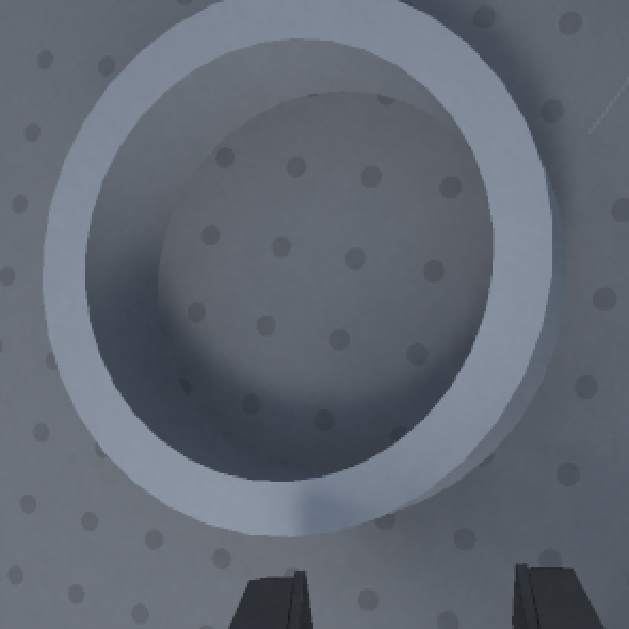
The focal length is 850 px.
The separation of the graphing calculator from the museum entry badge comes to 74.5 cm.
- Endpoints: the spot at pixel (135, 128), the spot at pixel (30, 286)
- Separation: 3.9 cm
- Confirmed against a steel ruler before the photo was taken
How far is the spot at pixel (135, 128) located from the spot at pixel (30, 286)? 3.9 cm
